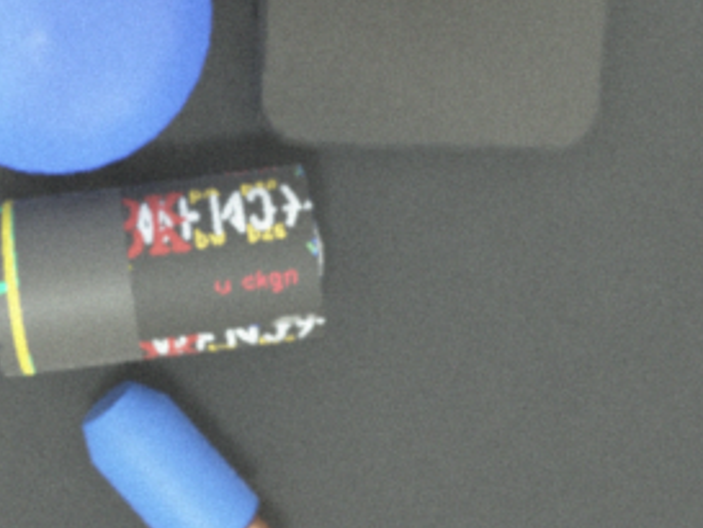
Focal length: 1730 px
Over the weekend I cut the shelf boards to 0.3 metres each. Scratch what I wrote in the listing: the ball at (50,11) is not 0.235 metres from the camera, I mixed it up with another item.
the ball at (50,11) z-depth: 0.276 metres.
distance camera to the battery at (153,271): 0.312 metres.
